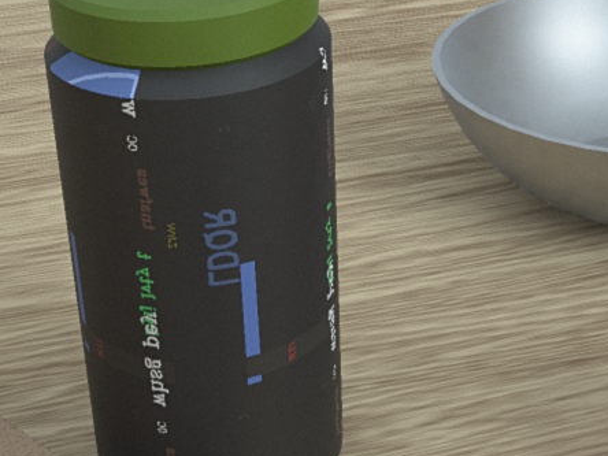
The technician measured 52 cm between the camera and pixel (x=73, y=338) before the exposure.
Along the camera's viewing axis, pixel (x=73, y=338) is 52 cm out.
